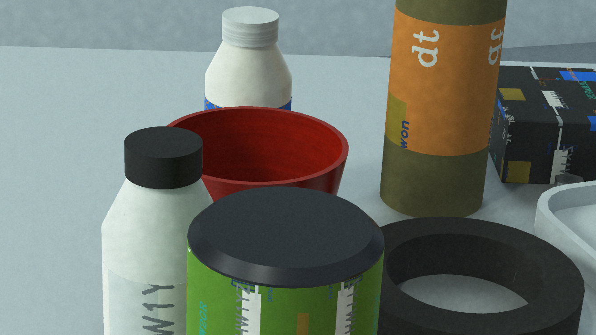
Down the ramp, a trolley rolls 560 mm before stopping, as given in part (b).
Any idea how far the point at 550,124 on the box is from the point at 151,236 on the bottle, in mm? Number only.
330
